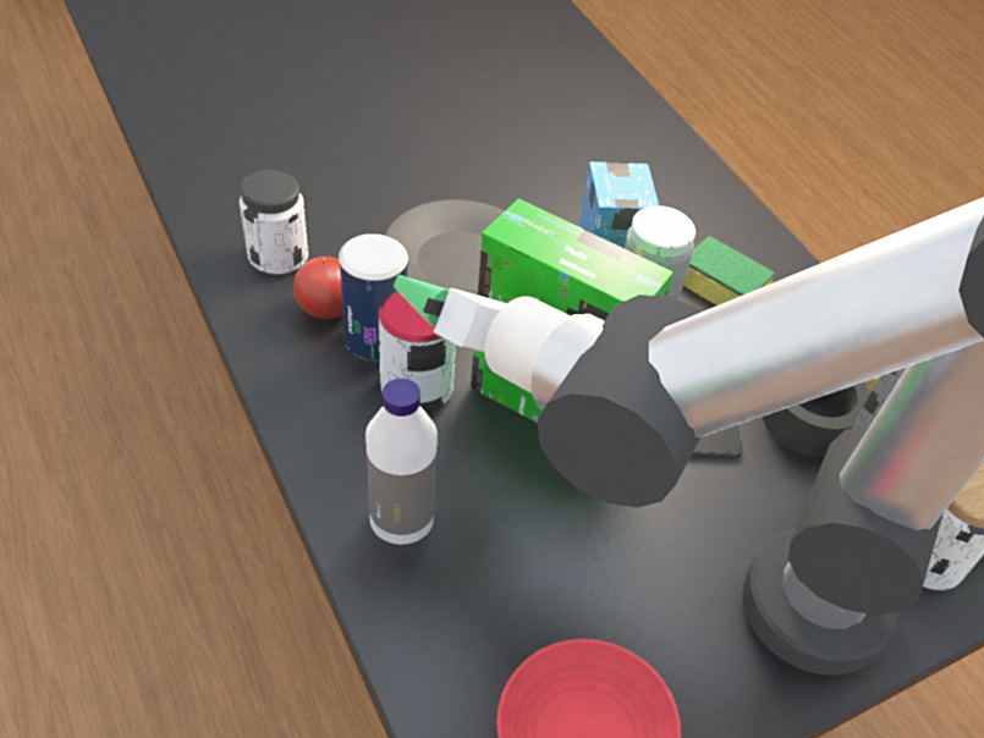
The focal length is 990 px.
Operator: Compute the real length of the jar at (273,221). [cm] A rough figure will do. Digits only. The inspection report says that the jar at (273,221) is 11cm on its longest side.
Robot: 11
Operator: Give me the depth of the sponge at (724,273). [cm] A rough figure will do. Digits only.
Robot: 116
